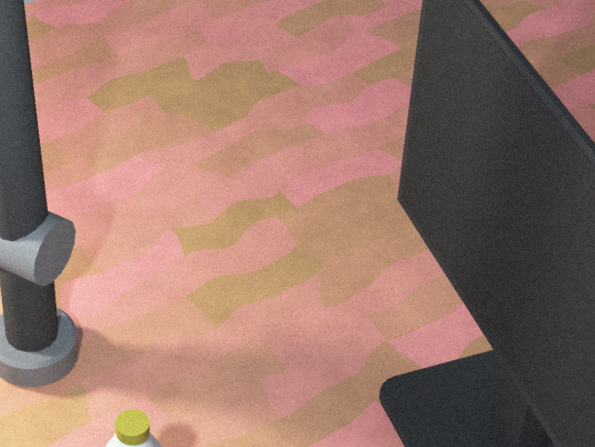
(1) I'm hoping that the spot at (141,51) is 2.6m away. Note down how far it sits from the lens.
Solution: 1.99m
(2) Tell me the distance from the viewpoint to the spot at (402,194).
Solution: 1.62m
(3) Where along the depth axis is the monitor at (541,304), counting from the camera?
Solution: 1.37m
